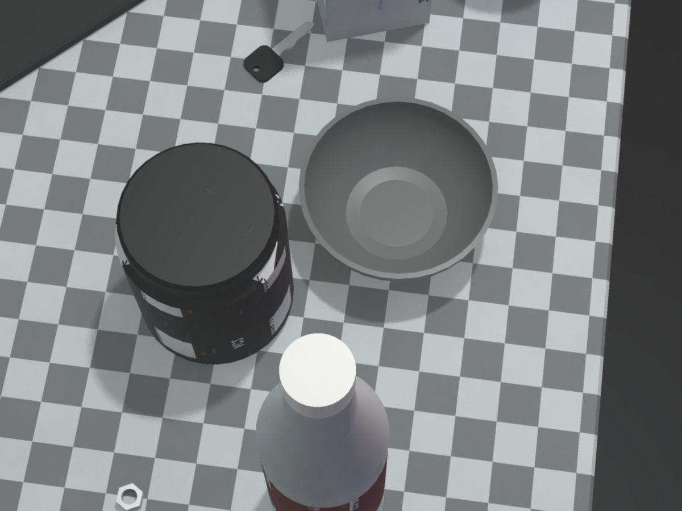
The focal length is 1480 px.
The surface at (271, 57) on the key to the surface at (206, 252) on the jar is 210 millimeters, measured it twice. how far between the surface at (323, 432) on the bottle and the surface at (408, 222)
Straight line: 265 millimeters.
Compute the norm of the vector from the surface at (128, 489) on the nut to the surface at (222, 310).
It comes to 126 millimeters.
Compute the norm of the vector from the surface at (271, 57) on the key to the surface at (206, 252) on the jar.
210 millimeters
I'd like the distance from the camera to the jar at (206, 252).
It's 736 millimeters away.
